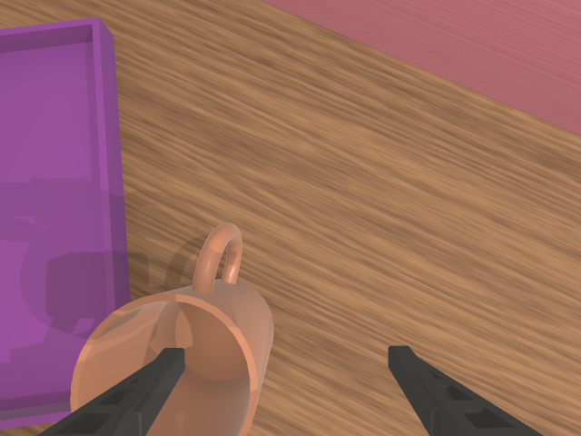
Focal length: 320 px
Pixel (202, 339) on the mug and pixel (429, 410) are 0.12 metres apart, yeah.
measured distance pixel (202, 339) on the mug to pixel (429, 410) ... 0.12 metres.
